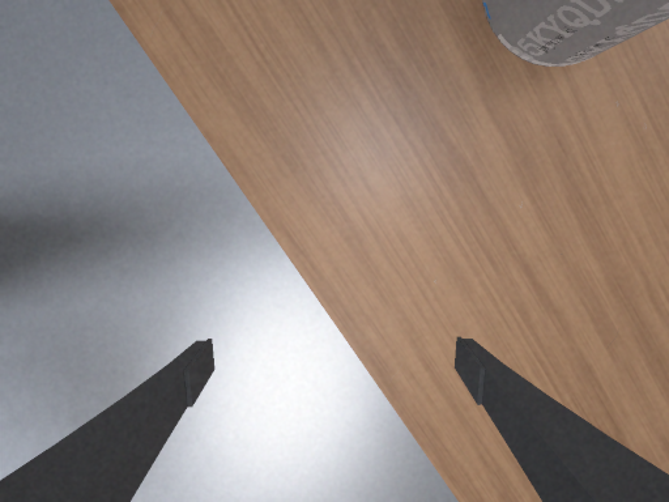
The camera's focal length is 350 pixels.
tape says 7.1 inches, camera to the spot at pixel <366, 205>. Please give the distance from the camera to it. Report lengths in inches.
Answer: 7.1 inches.
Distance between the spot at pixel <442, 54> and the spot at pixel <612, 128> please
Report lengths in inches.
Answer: About 3.6 inches.
